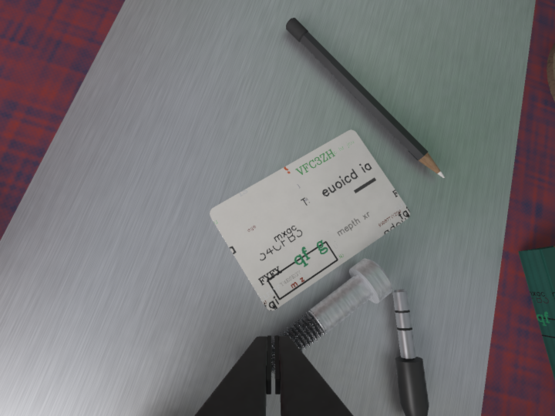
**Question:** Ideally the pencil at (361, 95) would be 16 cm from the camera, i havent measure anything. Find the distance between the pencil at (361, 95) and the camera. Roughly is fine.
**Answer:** 17 cm

